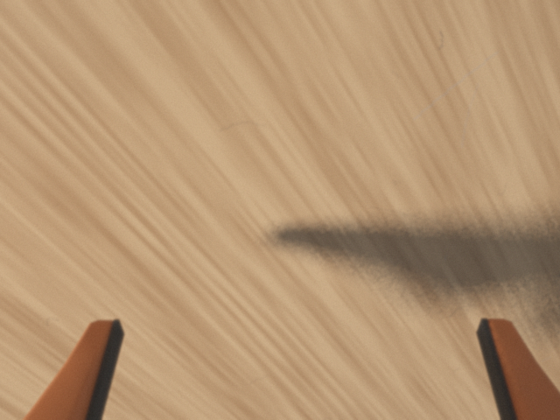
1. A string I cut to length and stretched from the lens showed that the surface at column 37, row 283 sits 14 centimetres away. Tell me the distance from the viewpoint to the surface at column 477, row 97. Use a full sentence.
Seen from the camera, the surface at column 477, row 97 lies at a depth of 14 centimetres.
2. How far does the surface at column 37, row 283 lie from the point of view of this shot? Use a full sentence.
The depth of the surface at column 37, row 283 is 14 centimetres.
